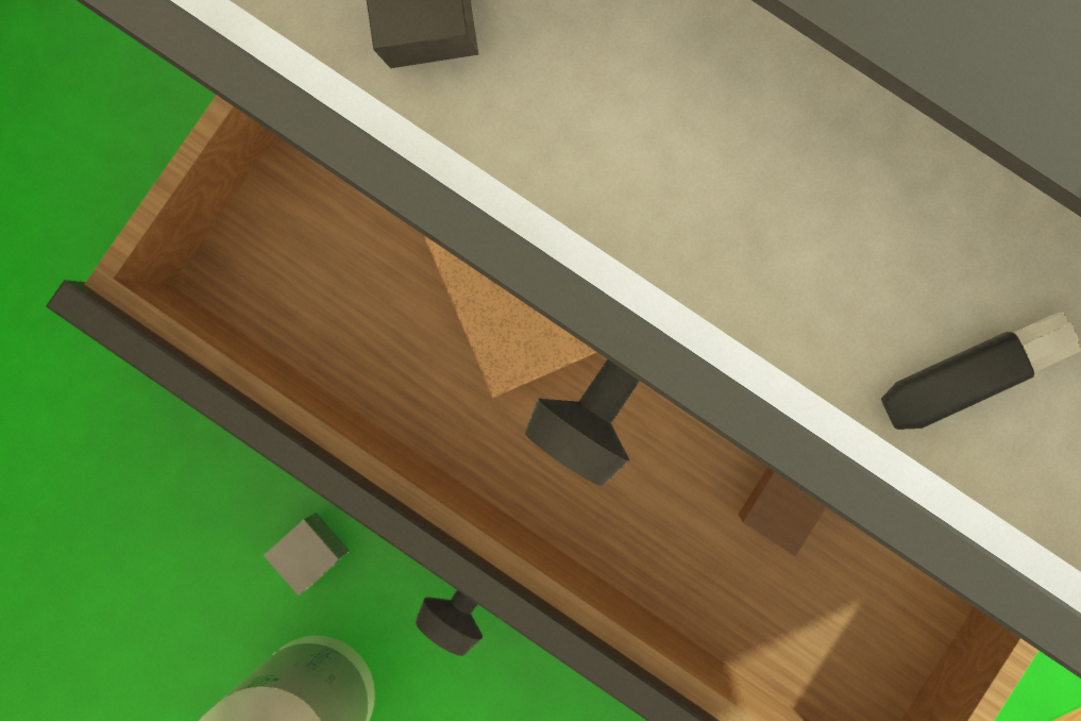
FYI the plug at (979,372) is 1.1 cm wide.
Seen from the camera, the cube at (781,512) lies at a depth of 41.6 cm.
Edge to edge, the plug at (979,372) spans 1.1 cm.
